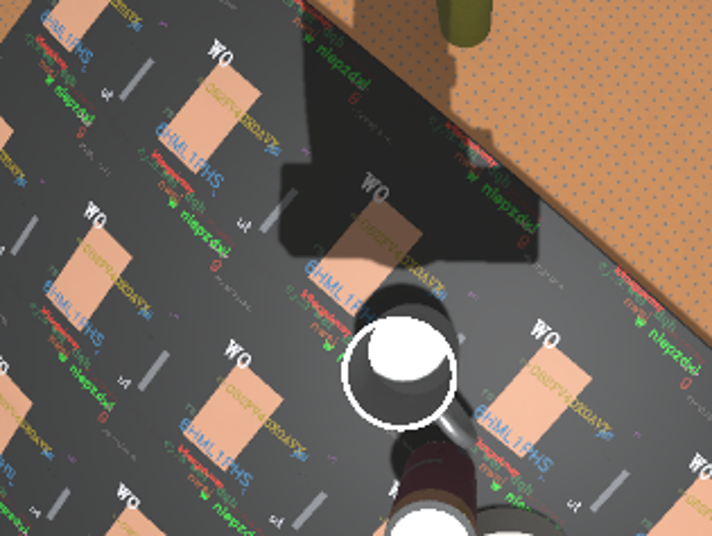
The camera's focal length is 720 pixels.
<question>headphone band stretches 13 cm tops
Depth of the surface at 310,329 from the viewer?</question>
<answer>52.6 cm.</answer>
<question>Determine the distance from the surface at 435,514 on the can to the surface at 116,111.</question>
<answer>38.7 cm.</answer>
